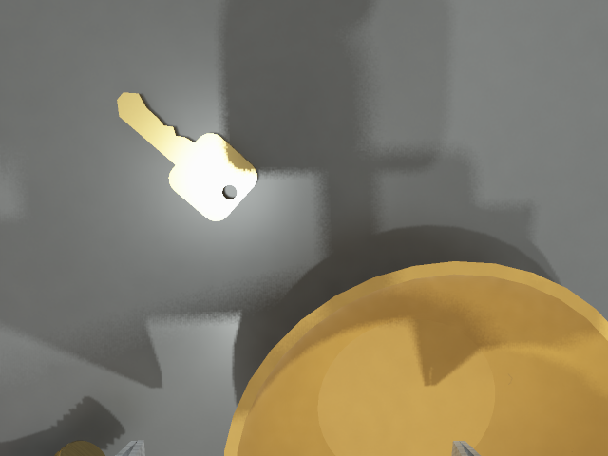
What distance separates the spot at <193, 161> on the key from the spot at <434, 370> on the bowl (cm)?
9.5cm

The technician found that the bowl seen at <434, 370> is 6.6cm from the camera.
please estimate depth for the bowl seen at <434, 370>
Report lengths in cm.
6.6cm

